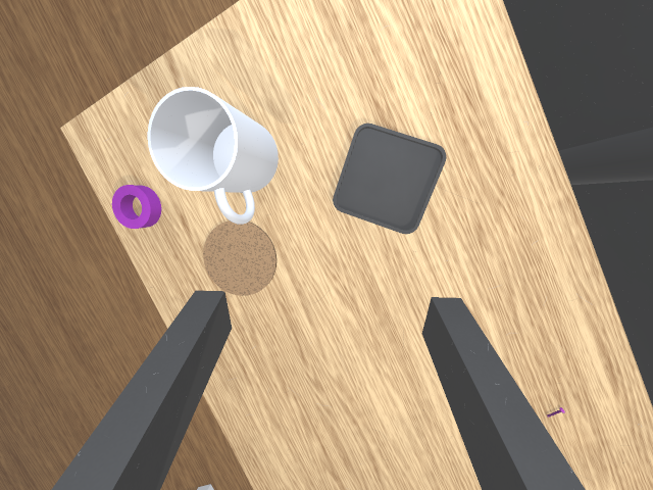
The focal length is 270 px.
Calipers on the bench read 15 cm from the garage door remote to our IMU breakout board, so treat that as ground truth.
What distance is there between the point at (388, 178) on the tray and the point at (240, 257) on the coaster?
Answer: Roughly 21.1 cm.
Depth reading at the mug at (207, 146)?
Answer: Roughly 32.6 cm.
